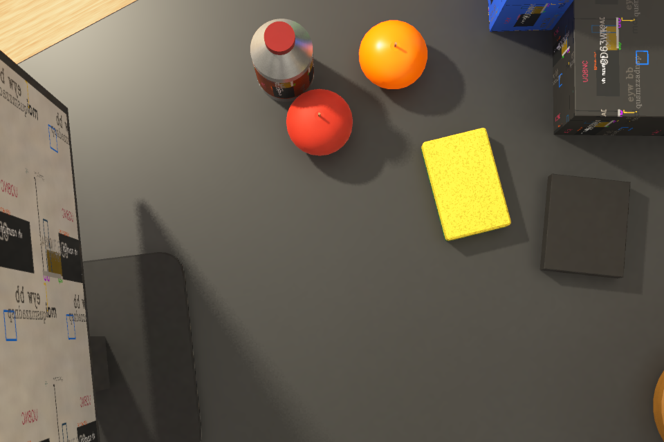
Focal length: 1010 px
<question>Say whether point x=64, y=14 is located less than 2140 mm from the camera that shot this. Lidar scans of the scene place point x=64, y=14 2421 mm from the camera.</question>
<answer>no</answer>
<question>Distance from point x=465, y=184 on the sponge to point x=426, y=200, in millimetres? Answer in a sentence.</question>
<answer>The Euclidean distance from point x=465, y=184 on the sponge to point x=426, y=200 measures 66 mm.</answer>
